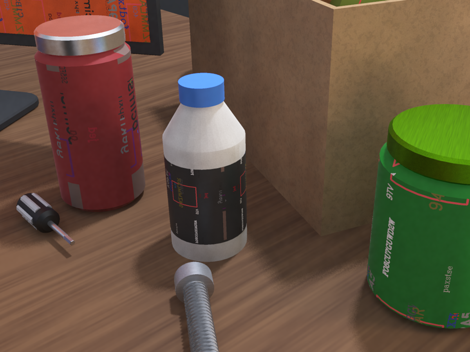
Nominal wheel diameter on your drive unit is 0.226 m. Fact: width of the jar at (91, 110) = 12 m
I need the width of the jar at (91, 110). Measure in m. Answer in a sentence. Roughly 0.069 m. The 12 m figure must have the wrong number or unit.
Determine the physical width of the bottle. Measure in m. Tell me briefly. About 0.055 m across.
